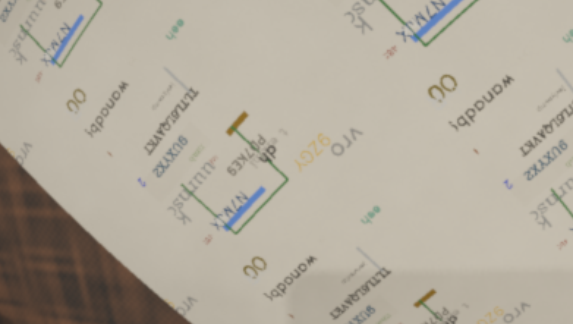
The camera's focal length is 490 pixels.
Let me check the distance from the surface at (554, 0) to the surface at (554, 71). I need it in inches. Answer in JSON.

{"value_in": 0.6}

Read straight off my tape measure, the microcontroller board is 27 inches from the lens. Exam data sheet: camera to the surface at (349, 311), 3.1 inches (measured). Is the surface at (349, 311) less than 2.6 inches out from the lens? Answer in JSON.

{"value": false}

